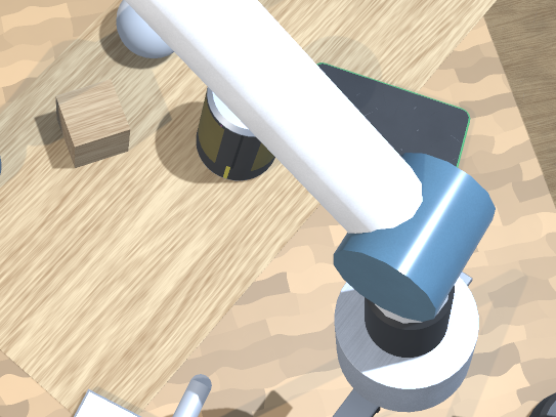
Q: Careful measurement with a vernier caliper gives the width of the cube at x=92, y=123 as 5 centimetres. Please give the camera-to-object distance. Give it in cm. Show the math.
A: True size ≈ 5.0 cm (your figure)
Opposite edges: (62, 132), (123, 113)
Size in the image = √((123 - 62)² + (132 - 113)²) = 64 px
Focal length ≈ 1170 px
Depth = focal length × true size / size in the image = 1170 × 5.0 / 64 = 91.4 cm
